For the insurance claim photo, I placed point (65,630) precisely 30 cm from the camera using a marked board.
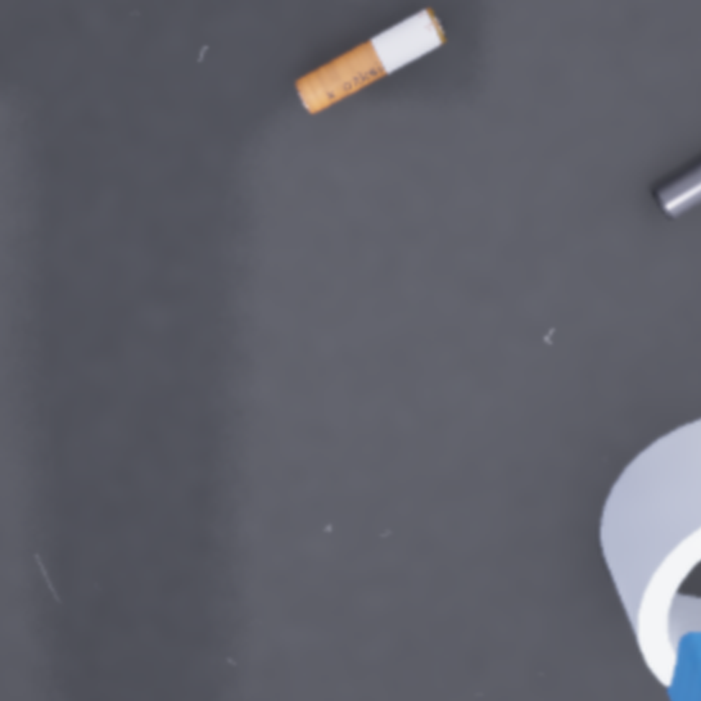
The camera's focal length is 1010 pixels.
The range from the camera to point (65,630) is 30 cm.
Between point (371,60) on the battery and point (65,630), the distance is 19 cm.
